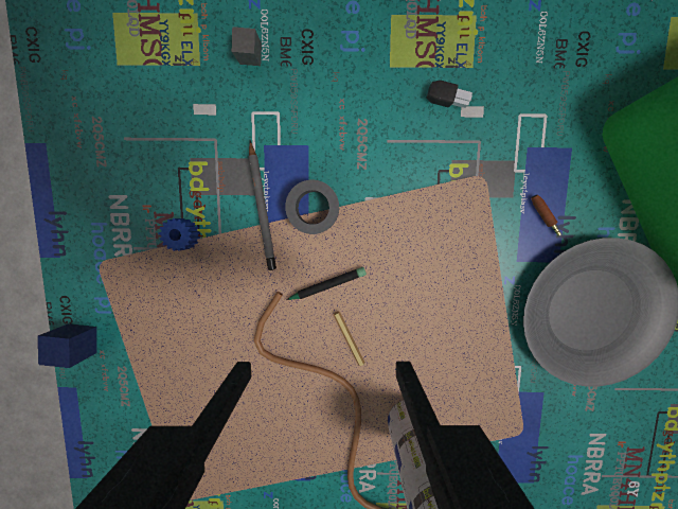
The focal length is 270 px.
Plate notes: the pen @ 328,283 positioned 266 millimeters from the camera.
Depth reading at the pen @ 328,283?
266 millimeters
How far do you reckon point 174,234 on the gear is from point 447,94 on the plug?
About 283 millimeters
